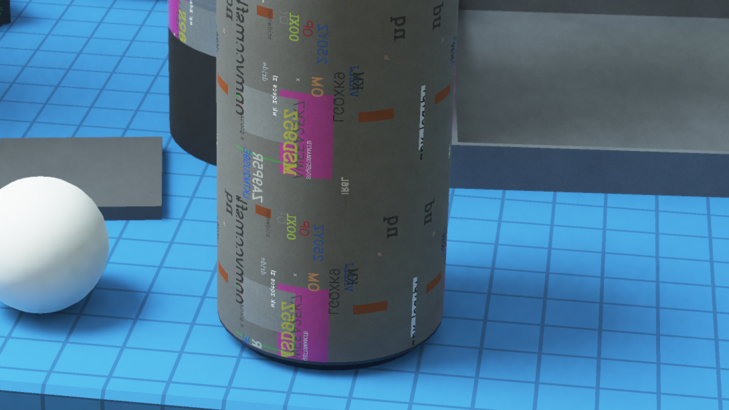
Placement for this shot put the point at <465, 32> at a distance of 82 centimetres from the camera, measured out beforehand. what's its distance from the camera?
82 centimetres.
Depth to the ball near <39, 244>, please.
58.8 centimetres.
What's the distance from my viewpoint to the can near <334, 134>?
55.1 centimetres.
